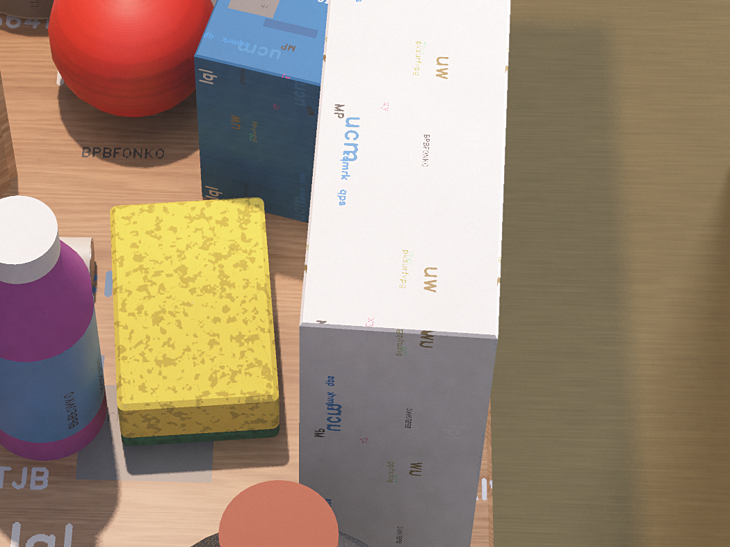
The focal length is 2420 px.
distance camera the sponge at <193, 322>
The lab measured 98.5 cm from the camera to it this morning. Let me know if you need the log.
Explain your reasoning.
Depth = 98.5 cm (from the question)
There's nothing to calculate: the depth is 98.5 cm.
